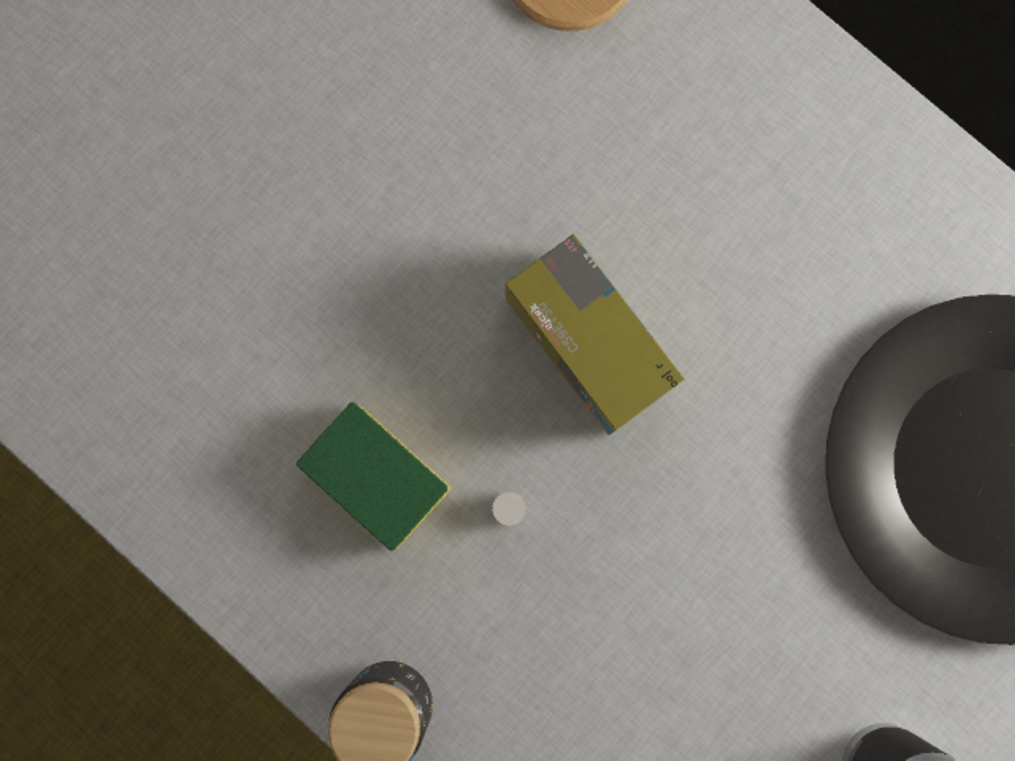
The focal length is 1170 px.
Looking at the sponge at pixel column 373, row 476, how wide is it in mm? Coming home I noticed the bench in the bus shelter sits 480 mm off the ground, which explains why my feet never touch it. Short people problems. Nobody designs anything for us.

63 mm

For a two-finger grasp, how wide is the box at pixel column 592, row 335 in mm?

66 mm

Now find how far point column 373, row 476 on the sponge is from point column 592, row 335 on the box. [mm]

192 mm

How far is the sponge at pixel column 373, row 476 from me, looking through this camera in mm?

865 mm

